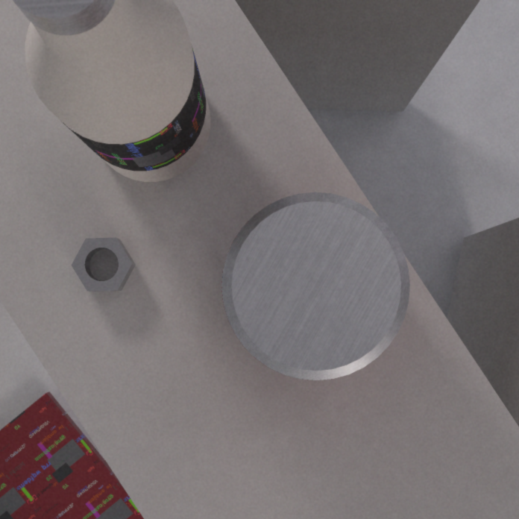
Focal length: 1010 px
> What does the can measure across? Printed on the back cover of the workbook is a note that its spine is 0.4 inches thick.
2.9 inches
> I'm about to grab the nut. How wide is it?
1.2 inches
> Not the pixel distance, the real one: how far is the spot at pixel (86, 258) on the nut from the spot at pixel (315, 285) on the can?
5.7 inches
